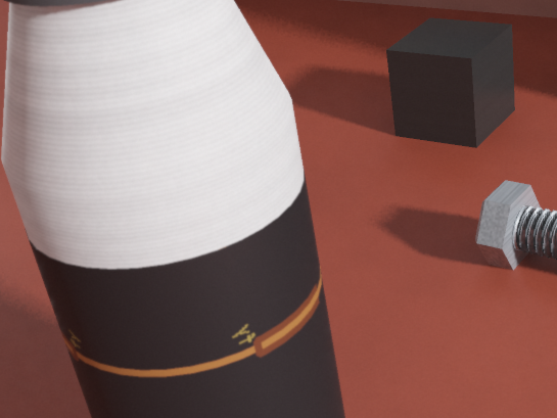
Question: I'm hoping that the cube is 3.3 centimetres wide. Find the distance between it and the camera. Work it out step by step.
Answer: Actual span ≈ 4.0 cm
Edges: (390, 84), (513, 80)
Span in pixels = √((513 − 390)² + (84 − 80)²) = 123 px
Focal length ≈ 1010 px
Depth = focal length × actual span / span in pixels = 1010 × 4.0 / 123 = 32.8 cm
